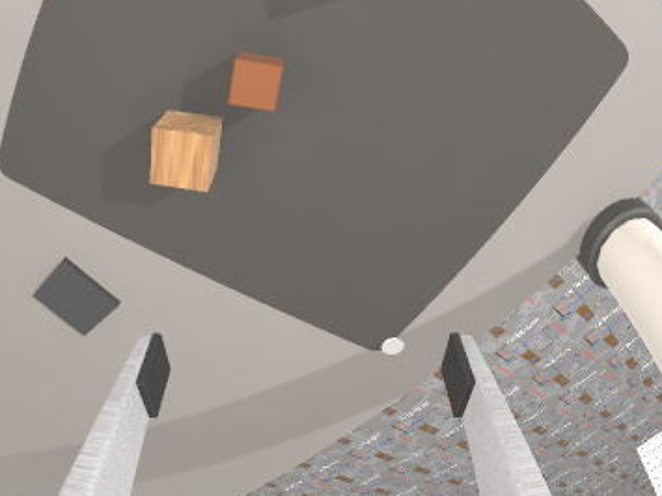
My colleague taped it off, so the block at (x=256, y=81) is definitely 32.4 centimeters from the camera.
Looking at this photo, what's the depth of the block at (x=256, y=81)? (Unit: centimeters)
32.4 cm
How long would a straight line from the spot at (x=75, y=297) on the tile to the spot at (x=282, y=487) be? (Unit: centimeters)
221.3 cm
